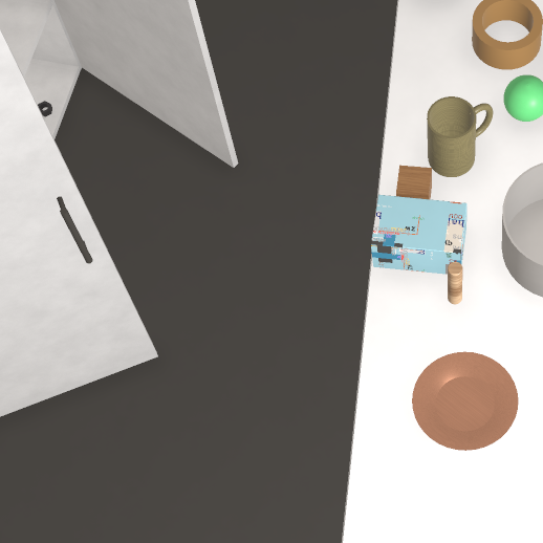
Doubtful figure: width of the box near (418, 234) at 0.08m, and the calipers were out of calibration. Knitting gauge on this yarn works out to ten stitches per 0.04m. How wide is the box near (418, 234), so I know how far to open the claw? 0.12m.
